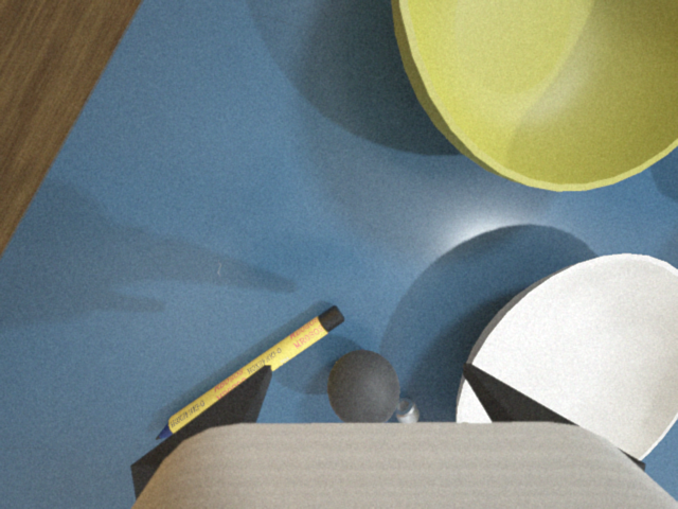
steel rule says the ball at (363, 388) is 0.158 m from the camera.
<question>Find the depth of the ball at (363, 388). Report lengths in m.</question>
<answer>0.158 m</answer>
